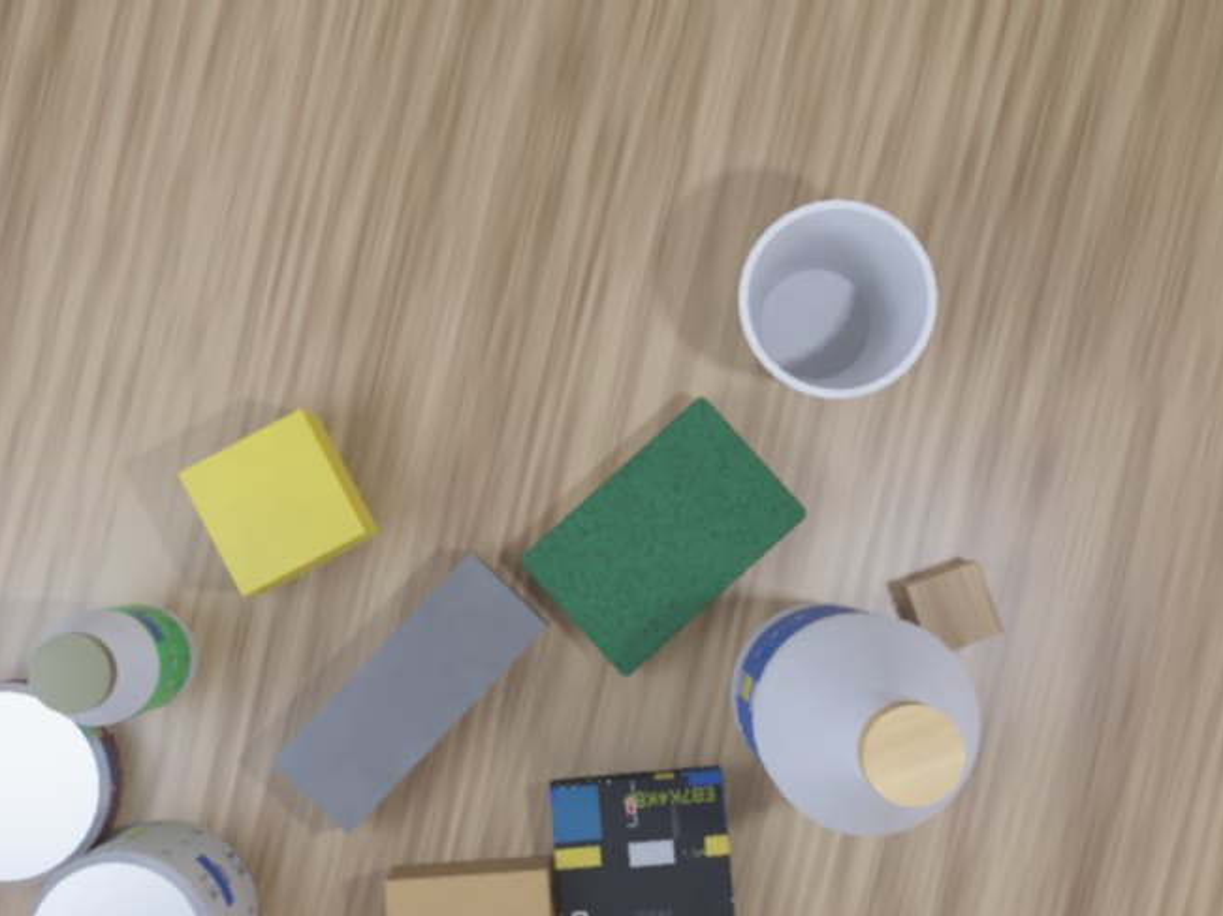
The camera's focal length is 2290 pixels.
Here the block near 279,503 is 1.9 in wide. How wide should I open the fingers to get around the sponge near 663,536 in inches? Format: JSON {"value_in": 2.1}
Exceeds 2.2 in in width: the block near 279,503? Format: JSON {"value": false}
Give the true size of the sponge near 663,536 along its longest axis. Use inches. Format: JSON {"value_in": 3.3}
